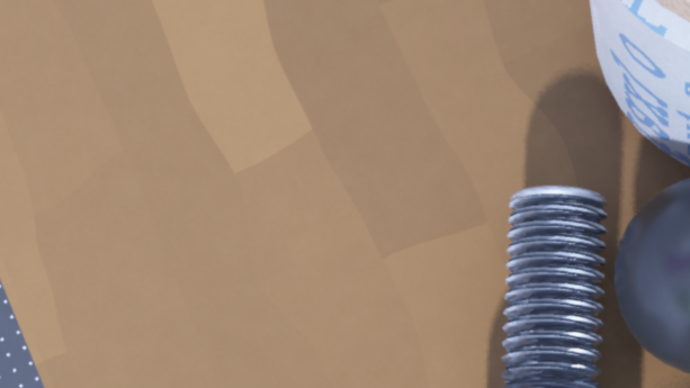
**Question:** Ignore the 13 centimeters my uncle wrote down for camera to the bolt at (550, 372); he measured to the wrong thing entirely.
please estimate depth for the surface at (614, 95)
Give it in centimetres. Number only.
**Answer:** 67.9

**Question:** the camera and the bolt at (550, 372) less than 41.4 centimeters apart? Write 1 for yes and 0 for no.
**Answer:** 0

